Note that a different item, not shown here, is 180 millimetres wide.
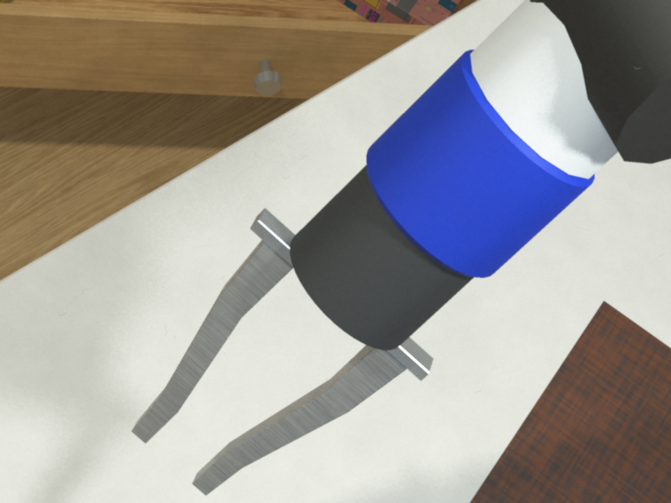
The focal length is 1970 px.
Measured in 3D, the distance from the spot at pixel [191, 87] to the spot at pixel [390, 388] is 781 millimetres.
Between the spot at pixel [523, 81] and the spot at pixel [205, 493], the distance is 255 millimetres.
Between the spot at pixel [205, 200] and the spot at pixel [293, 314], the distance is 85 millimetres.
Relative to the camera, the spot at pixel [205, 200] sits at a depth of 1120 millimetres.
